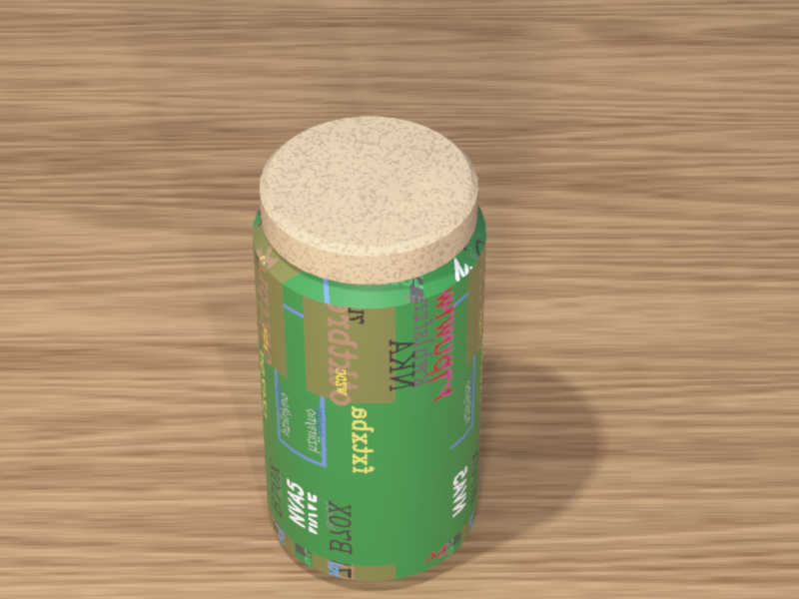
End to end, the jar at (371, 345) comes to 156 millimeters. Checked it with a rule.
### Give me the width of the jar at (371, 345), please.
About 70 millimeters

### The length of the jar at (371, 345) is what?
156 millimeters

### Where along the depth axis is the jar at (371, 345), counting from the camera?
About 694 millimeters

